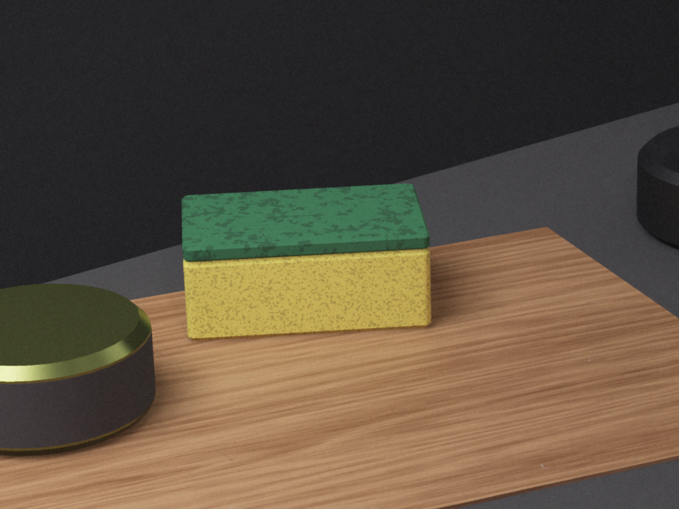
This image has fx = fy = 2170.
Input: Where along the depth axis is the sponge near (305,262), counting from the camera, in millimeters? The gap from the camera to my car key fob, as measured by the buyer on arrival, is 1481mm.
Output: About 851 mm
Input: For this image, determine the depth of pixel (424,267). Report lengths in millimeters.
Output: About 855 mm
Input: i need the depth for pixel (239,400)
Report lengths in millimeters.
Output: About 809 mm
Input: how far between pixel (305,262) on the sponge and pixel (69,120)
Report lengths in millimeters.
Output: About 458 mm
